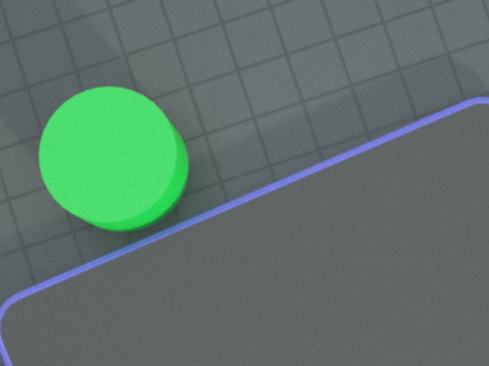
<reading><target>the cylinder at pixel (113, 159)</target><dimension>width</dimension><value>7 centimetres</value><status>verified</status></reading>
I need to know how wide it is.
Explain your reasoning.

True size ~ 7.0 cm (given)
No estimate is needed, so the answer is 7.0 cm.
